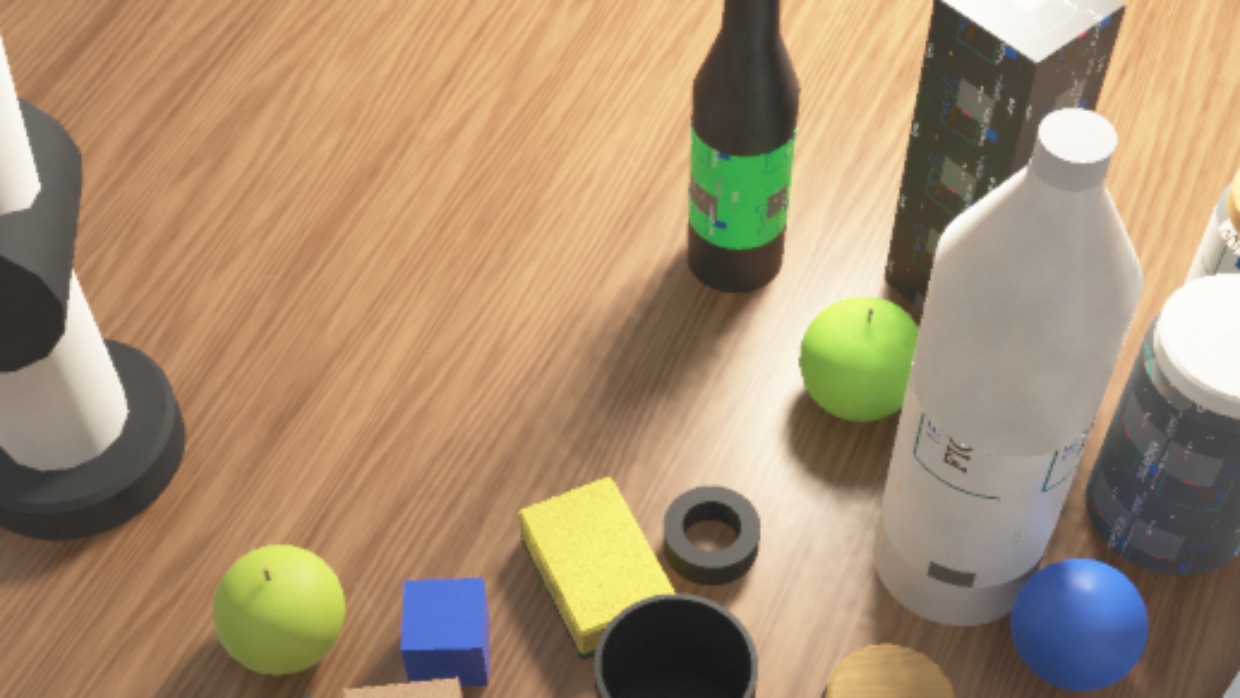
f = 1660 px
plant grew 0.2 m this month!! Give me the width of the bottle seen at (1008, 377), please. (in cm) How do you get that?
Depth ~ 73.6 cm
Endpoints: (918, 331), (1102, 400)
Apparent span = sqrt((1102 - 918)**2 + (400 - 331)**2) = 197 px
Actual span = depth * apparent span / focal length = 73.6 * 197 / 1660 = 8.7 cm
